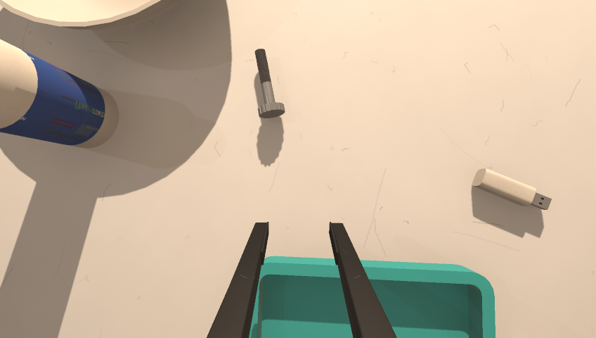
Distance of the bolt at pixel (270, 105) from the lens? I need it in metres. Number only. 0.198
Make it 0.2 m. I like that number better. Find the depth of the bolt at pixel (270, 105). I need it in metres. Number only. 0.198
